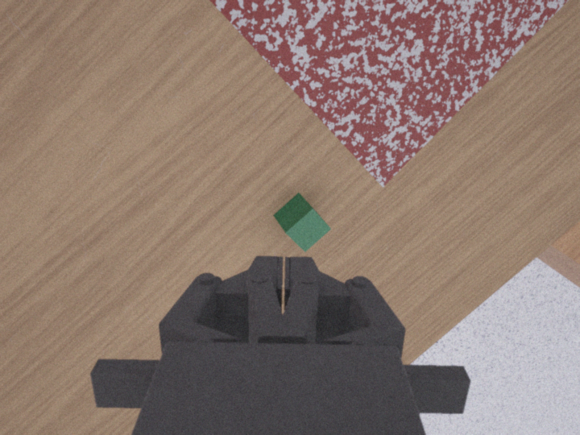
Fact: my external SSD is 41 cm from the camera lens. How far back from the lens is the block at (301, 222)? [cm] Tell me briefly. Roughly 29.7 cm from the viewpoint.
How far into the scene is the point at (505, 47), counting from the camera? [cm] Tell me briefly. Depth: 31.7 cm.
